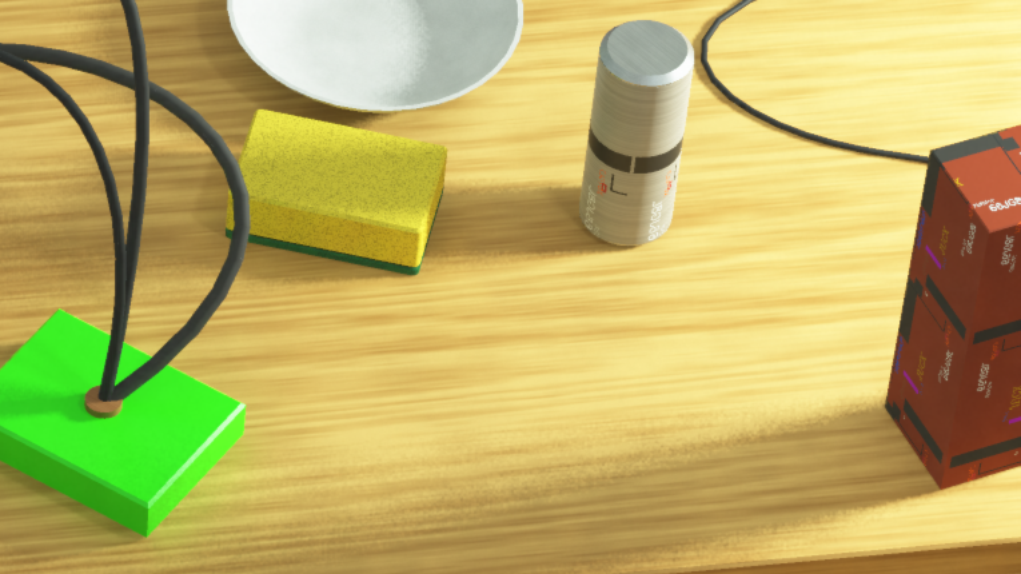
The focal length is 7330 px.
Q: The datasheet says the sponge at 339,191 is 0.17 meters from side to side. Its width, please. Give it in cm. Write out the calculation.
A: Actual span = 17.0 cm, as given
Answer: 17.0 cm
